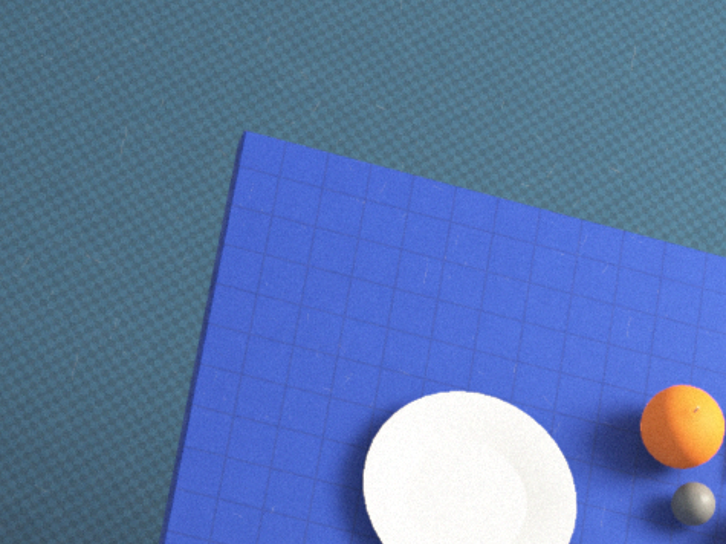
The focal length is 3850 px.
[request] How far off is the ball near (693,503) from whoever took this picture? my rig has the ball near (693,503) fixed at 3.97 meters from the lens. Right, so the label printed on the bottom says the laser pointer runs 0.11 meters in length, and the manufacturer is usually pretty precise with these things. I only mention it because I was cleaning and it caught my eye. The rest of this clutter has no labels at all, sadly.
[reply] 3.97 meters
